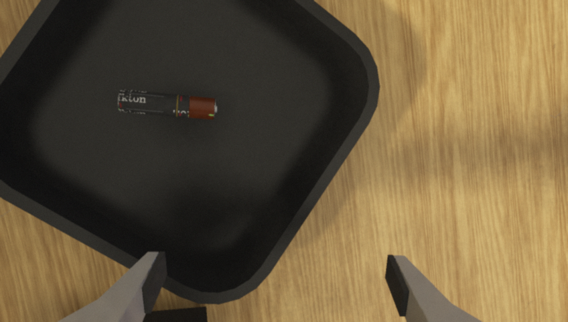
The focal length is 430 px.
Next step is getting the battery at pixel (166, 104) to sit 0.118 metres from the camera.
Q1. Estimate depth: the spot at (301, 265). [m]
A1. The distance from the camera to the spot at (301, 265) is 0.236 metres.

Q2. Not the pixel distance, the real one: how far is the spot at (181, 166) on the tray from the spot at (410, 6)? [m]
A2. Straight-line distance, the spot at (181, 166) on the tray to the spot at (410, 6): 0.151 metres.

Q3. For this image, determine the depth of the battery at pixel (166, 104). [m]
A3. The depth of the battery at pixel (166, 104) is 0.2 metres.

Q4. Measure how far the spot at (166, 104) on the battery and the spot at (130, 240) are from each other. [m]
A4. Measured in 3D, the distance from the spot at (166, 104) on the battery to the spot at (130, 240) is 0.066 metres.

